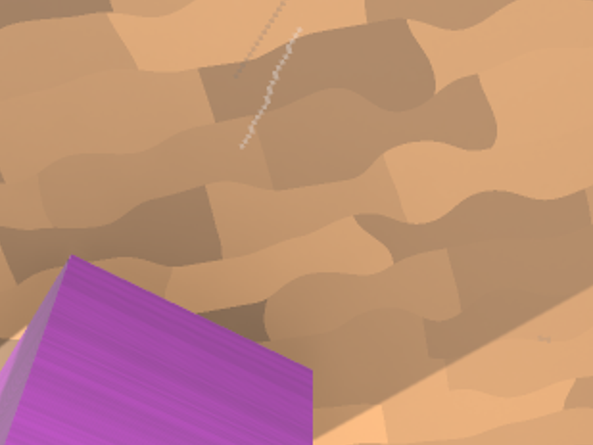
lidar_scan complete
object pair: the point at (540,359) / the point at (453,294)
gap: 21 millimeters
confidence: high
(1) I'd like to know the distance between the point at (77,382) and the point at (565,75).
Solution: 80 millimeters
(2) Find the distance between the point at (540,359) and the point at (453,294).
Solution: 21 millimeters
